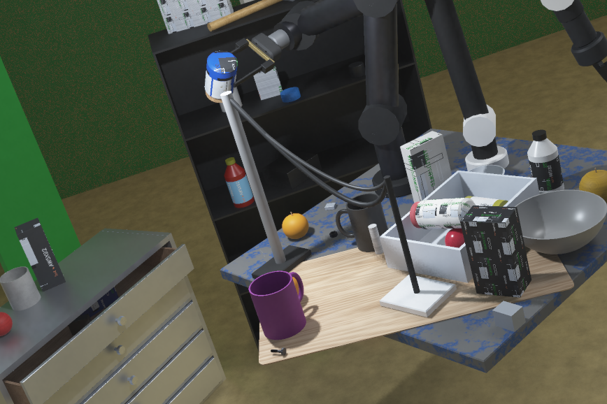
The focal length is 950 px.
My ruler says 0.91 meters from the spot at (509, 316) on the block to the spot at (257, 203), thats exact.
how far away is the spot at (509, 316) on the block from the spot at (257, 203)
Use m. 0.91 meters
